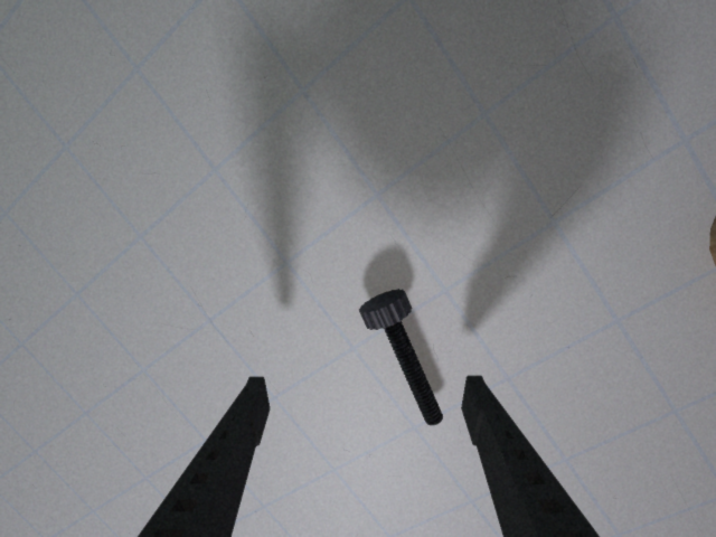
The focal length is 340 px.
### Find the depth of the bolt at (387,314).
approximately 12.1cm

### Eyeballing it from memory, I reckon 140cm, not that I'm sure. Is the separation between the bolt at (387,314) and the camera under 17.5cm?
yes

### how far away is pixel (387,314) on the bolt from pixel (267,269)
approximately 5.6cm

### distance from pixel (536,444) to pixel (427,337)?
approximately 6.8cm

